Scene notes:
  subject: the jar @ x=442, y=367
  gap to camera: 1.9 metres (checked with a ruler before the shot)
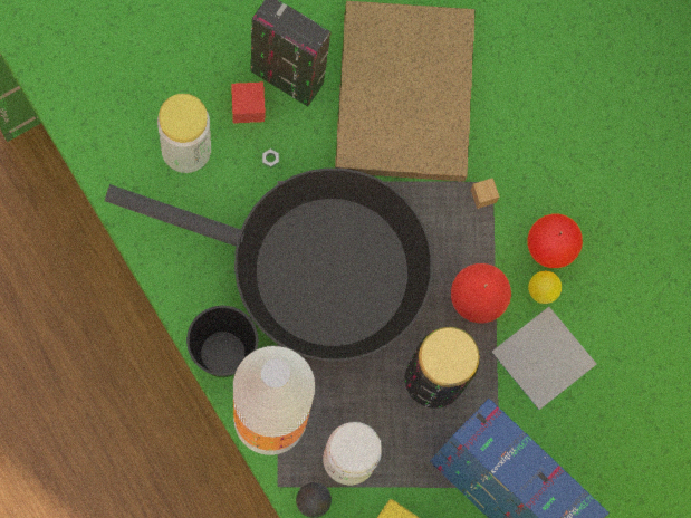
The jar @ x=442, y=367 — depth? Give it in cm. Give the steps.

Distance from the camera = 190.0 cm (given)
So the depth is 190.0 cm.
